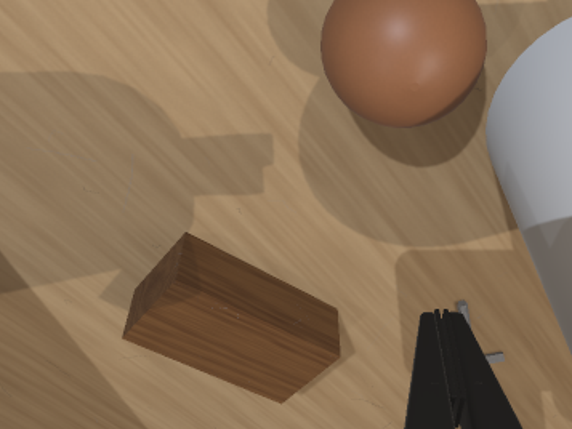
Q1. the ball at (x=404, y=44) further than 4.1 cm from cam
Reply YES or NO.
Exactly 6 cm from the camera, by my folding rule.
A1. YES

